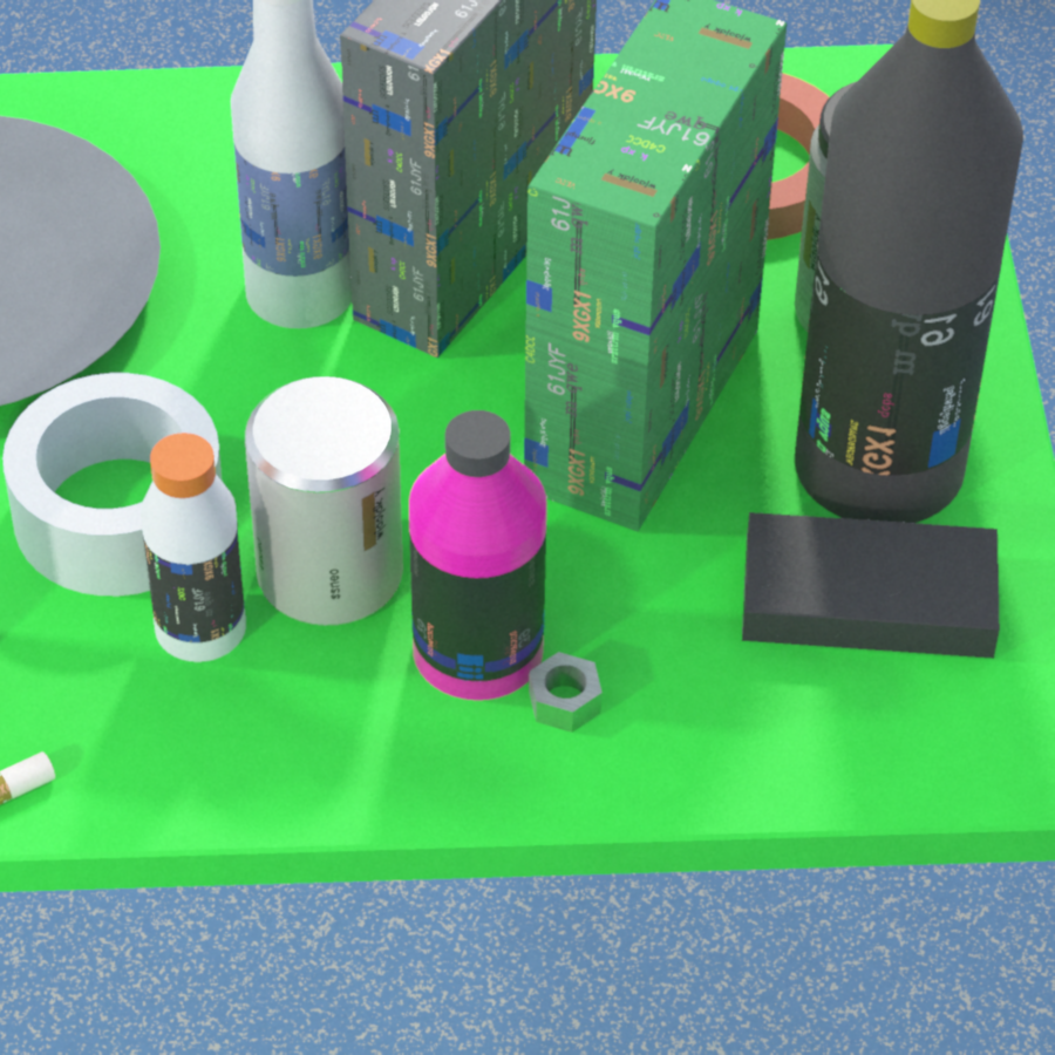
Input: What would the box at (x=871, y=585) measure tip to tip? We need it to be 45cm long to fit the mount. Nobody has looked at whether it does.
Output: 12cm
